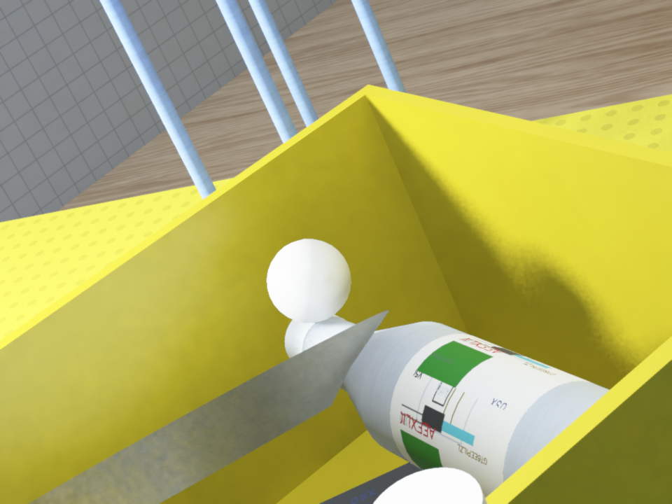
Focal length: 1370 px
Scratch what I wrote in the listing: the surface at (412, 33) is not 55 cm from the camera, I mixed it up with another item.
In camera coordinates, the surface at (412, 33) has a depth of 337 cm.
